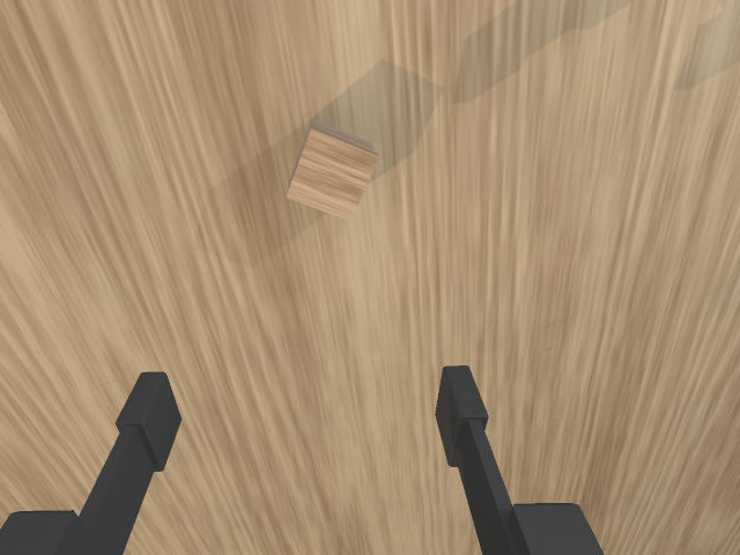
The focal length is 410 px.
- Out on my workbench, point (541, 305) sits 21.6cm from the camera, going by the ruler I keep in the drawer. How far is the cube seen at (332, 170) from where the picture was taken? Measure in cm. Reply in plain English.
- That's 14.5cm.
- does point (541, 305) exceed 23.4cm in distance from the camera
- No.
